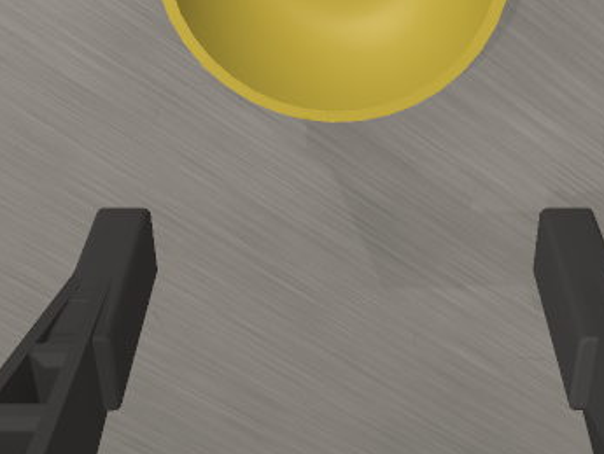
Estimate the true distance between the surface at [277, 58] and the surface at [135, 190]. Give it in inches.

Roughly 2.6 inches.

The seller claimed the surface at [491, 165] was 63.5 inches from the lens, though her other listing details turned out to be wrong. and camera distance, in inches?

Roughly 10.7 inches.

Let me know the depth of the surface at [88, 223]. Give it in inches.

Roughly 11.6 inches from the viewpoint.

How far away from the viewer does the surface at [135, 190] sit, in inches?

The camera is 11.3 inches from the surface at [135, 190].

